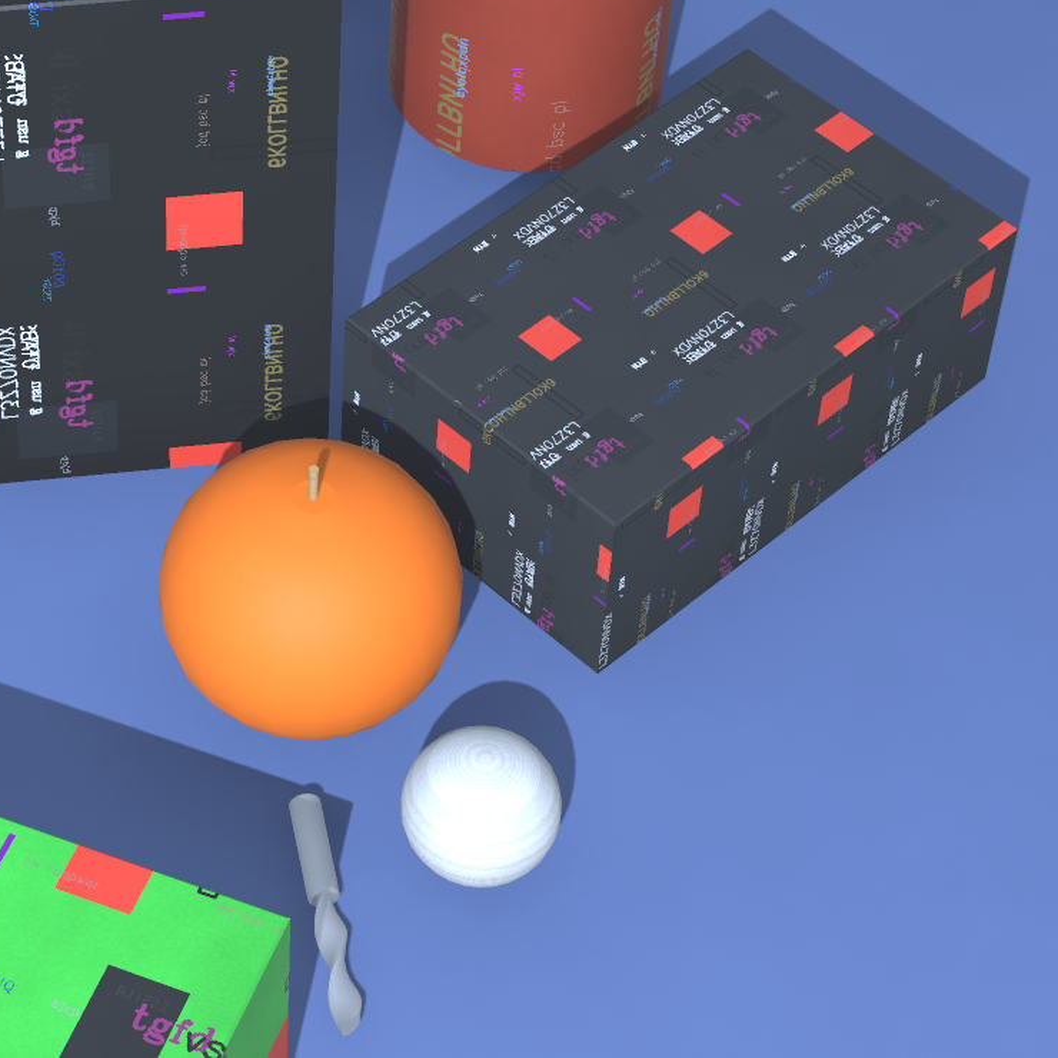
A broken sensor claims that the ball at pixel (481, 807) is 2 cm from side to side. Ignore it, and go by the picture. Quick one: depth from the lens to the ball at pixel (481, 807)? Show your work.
Actual span ~ 3.9 cm
Opposite edges: (419, 855), (543, 756)
Span in the image = sqrt((543 - 419)**2 + (855 - 756)**2) = 159 px
Focal length ~ 3790 px
Distance = focal length * actual span / span in the image = 3790 * 3.9 / 159 = 93.0 cm
